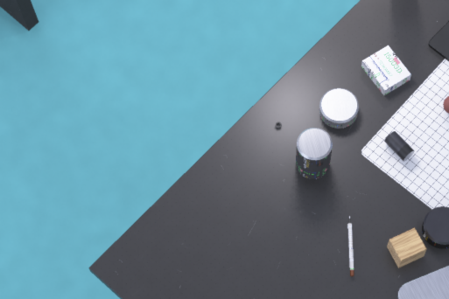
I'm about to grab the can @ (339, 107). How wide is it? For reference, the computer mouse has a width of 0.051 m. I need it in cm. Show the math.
Depth ≈ 239.9 cm
Edges: (319, 108), (358, 108)
Span in pixels = 358 − 319 = 39 px
Focal length ≈ 1110 px
True span = depth × span in pixels / focal length = 239.9 × 39 / 1110 = 8.4 cm
